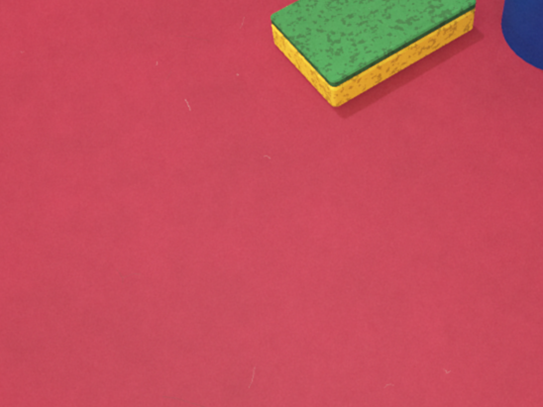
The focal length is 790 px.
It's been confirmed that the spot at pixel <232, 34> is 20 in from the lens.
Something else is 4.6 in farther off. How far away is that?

24.6 in

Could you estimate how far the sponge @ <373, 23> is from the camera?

18.4 in

